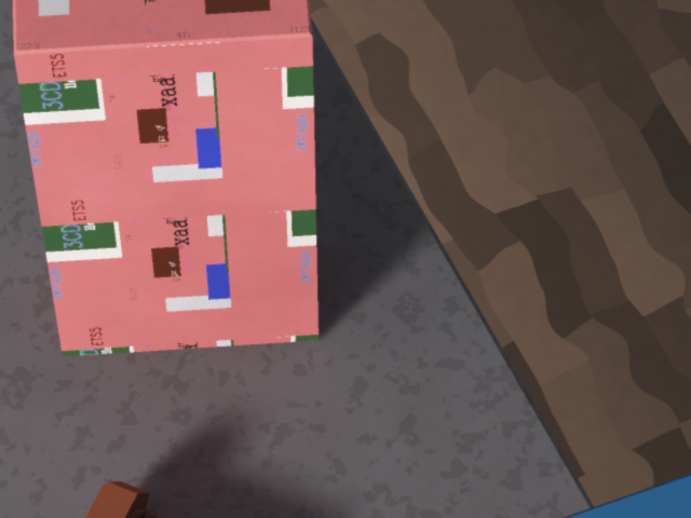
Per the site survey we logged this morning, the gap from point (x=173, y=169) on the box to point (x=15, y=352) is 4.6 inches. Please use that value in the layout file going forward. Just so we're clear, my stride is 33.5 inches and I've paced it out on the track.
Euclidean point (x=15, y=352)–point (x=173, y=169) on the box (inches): 4.6
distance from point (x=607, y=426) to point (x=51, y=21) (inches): 37.3
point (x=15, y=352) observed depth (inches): 39.3
